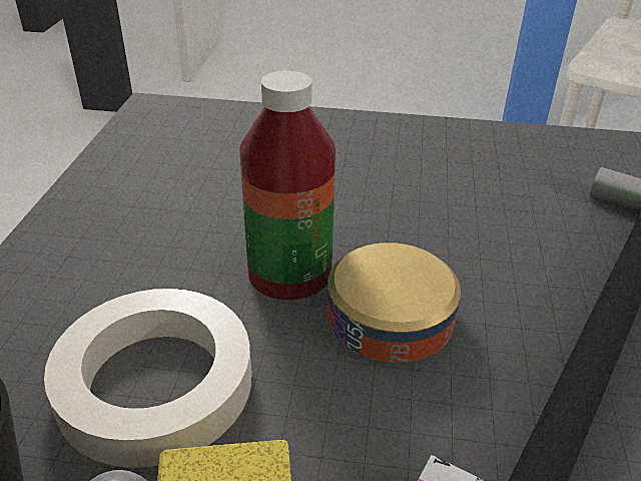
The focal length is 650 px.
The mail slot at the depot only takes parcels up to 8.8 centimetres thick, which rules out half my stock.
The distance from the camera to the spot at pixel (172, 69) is 244 centimetres.
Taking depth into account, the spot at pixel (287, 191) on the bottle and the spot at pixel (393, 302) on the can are 9 centimetres apart.
